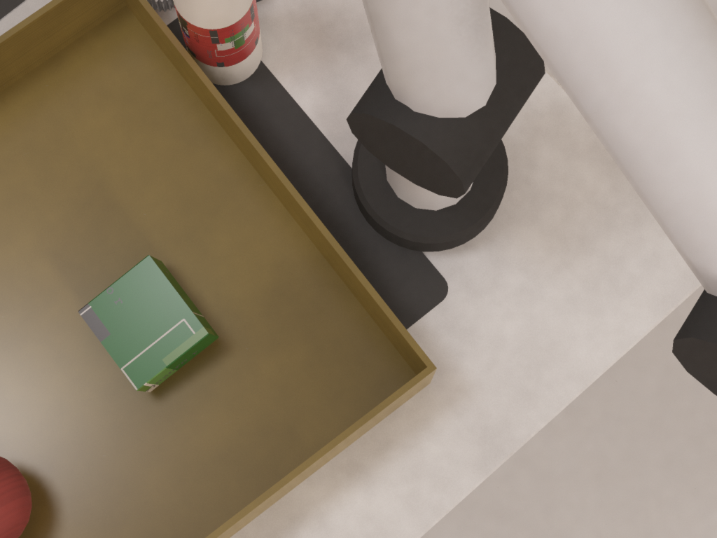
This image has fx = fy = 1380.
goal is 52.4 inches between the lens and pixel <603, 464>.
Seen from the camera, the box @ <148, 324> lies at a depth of 40.5 inches.
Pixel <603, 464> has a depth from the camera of 67.9 inches.
